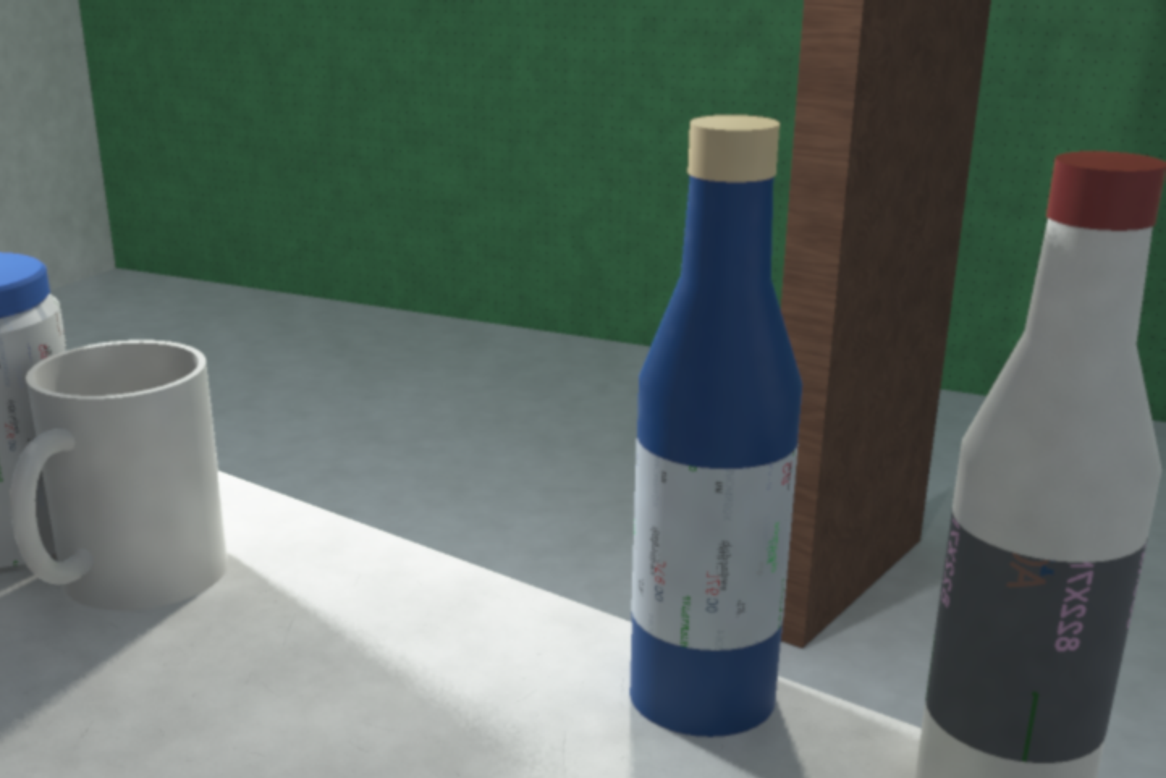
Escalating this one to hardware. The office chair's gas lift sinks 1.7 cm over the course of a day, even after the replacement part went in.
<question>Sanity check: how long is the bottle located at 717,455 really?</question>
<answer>Approximately 23.5 cm</answer>
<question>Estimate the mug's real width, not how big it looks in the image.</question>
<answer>Approximately 9.5 cm</answer>
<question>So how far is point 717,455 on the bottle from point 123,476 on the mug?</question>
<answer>Approximately 27.3 cm</answer>
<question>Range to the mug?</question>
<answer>Approximately 58.8 cm</answer>
